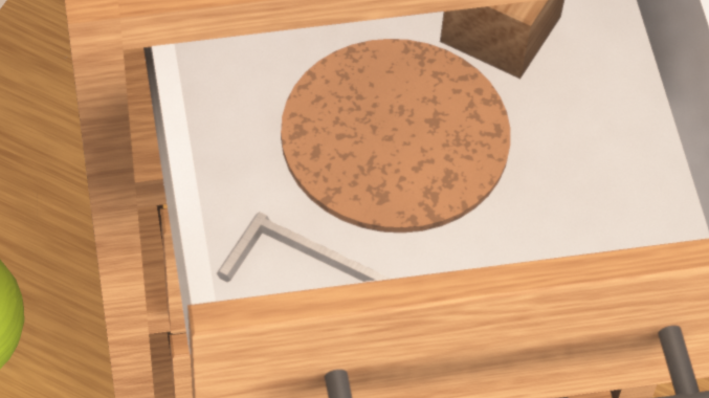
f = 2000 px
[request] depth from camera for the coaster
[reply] Maybe 75.8 cm.
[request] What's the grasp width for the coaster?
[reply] Close to 8.7 cm.
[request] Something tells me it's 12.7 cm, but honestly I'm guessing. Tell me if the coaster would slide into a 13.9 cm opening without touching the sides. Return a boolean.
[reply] True
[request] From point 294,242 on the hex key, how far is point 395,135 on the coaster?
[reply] Estimated: 6.2 cm.
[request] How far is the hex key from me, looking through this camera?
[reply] Roughly 73.3 cm from the viewpoint.
